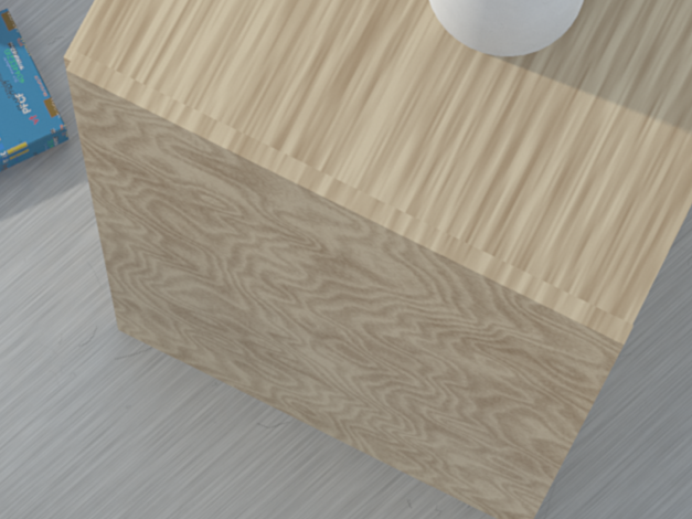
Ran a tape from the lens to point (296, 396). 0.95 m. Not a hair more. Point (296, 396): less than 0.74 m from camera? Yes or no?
No
